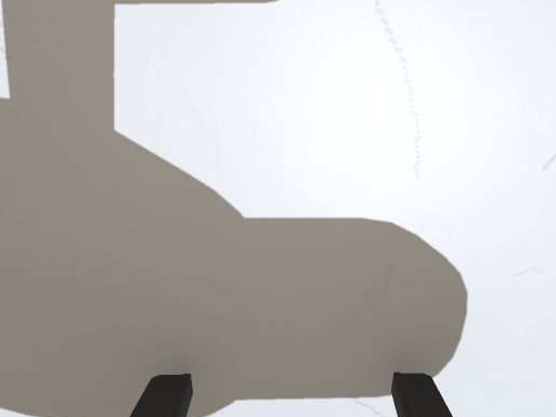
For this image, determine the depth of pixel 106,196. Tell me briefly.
Roughly 83 millimetres from the viewpoint.
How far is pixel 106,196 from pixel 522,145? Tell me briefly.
Close to 81 millimetres.
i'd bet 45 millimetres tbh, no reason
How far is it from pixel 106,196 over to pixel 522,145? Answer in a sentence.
The distance is about 81 millimetres.
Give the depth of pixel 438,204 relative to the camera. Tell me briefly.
Close to 81 millimetres.
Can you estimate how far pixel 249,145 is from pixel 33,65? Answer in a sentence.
My estimate is 38 millimetres.
